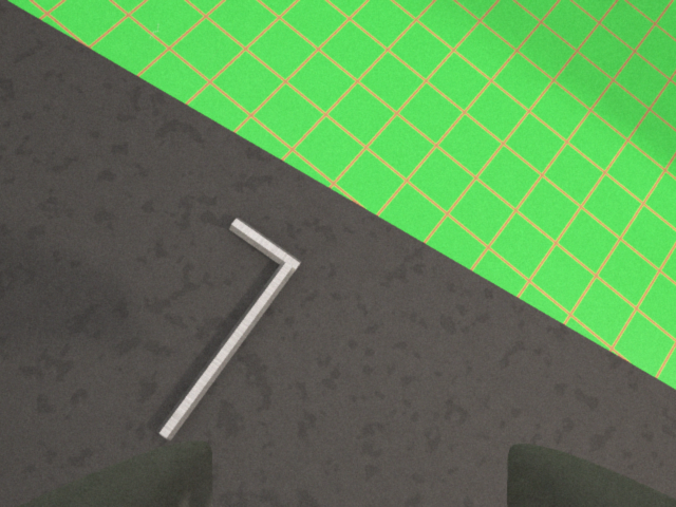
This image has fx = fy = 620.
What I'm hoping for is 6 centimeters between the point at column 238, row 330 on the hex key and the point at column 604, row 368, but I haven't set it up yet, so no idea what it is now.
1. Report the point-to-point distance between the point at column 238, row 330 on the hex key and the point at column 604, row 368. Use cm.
15.4
